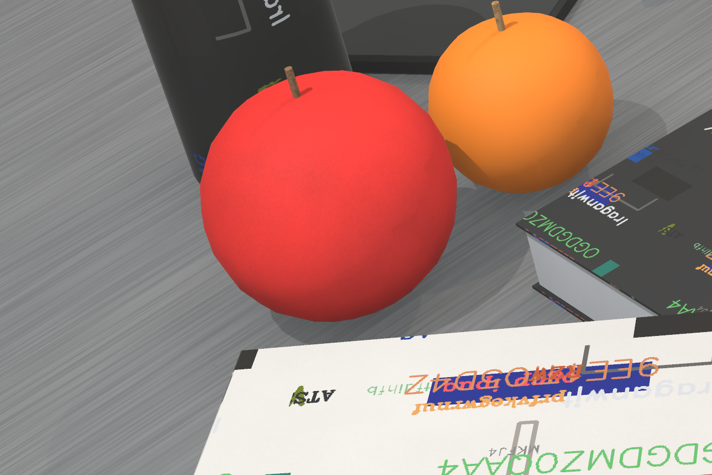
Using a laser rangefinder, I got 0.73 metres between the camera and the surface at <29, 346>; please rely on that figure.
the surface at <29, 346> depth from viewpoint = 0.73 metres
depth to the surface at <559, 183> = 0.717 metres
